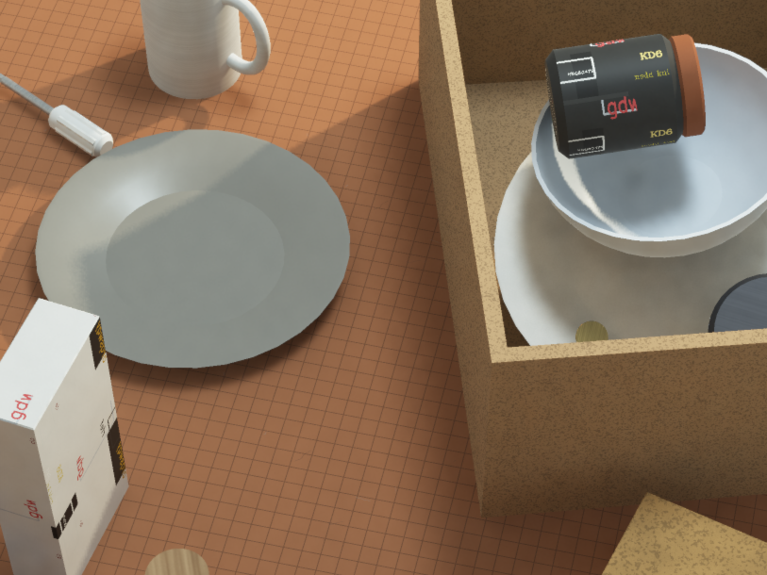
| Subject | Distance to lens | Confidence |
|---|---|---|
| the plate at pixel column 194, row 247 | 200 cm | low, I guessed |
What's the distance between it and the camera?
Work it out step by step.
True size: about 21.7 cm
Edge pixels: (36, 248), (349, 248)
Size in pixels = 349 - 36 = 313 px
Focal length: about 2170 px
Distance from the camera = focal length * true size / size in pixels = 2170 * 21.7 / 313 = 150.4 cm
